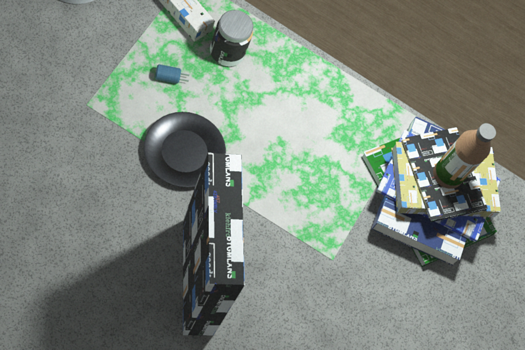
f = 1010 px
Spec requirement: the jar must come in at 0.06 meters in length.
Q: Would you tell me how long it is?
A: 0.12 meters
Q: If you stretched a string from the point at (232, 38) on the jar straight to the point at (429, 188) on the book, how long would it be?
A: 0.47 meters
